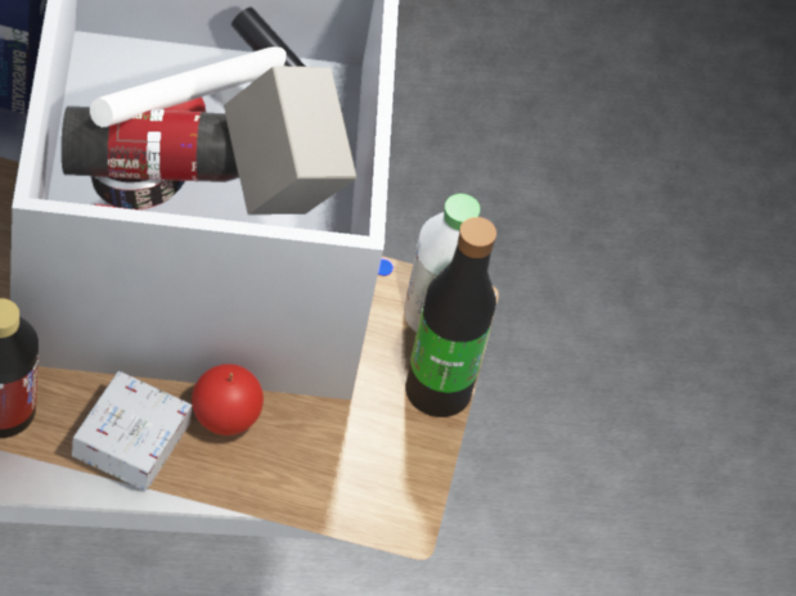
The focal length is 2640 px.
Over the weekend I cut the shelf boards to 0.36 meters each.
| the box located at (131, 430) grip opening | 0.08 meters |
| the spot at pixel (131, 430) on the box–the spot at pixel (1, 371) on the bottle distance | 0.13 meters |
